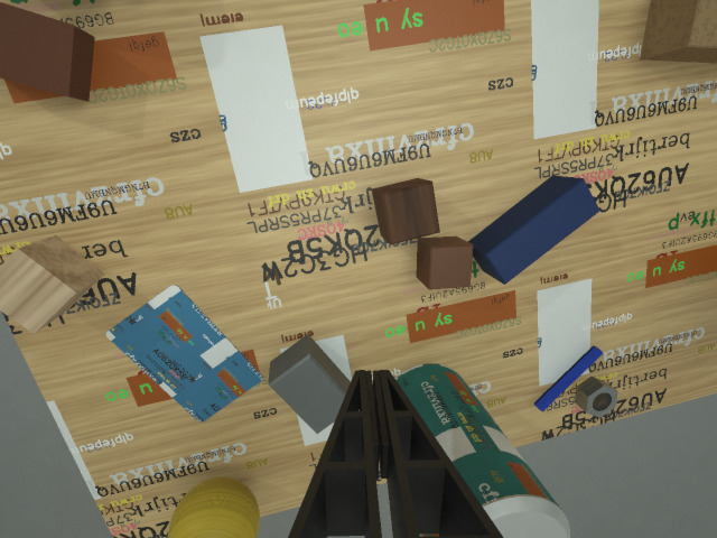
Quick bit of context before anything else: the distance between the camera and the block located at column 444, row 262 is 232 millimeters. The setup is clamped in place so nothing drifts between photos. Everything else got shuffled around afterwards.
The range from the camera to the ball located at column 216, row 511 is 239 millimeters.
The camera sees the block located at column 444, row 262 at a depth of 232 millimeters.
